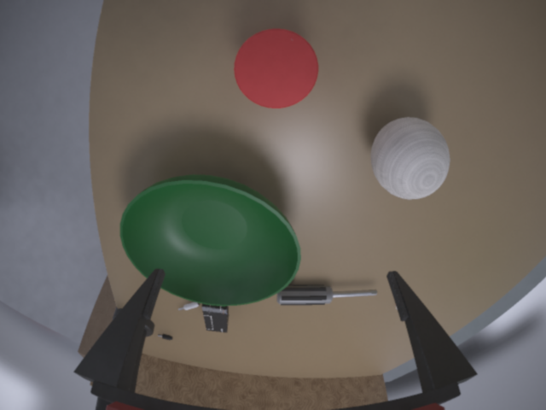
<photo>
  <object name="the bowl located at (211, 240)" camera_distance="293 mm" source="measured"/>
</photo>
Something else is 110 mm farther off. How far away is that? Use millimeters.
403
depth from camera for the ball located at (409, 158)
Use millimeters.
163
